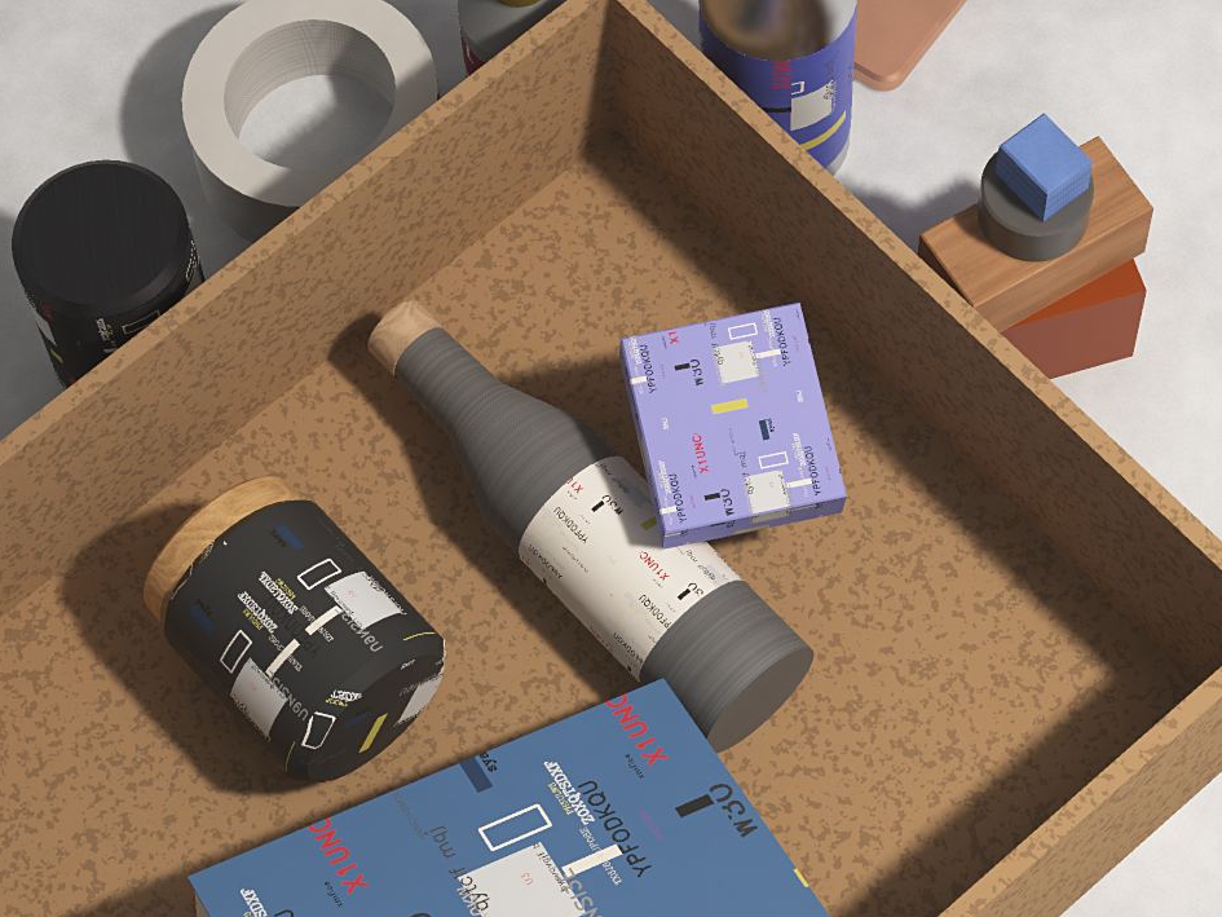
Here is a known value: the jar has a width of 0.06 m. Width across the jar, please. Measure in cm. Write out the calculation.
Physical span ≈ 6.0 cm (your figure)
There's nothing to calculate: the width is 6.0 cm.
